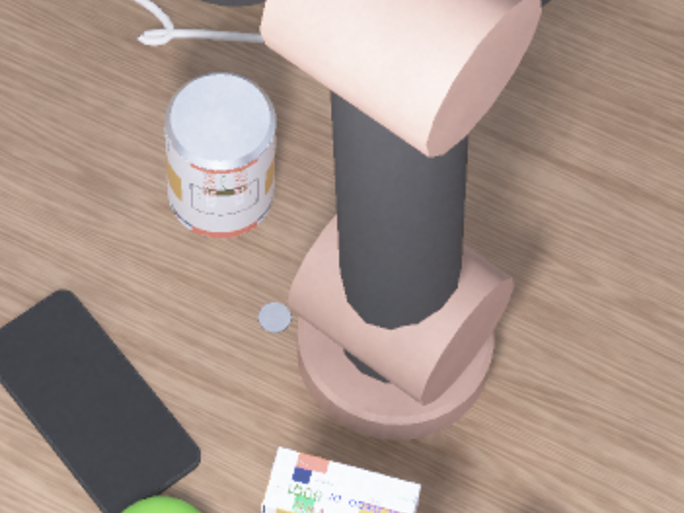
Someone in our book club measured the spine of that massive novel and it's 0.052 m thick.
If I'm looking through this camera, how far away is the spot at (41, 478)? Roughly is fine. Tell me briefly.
Roughly 1.9 m.
